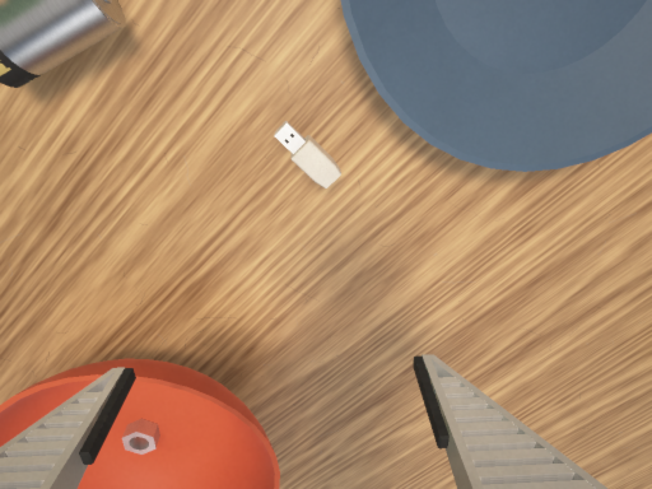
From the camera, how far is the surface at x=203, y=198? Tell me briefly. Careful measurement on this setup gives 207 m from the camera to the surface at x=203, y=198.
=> 207 m can't be right. It looks like about 207 mm.
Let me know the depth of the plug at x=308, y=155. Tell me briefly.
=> Roughly 188 mm.
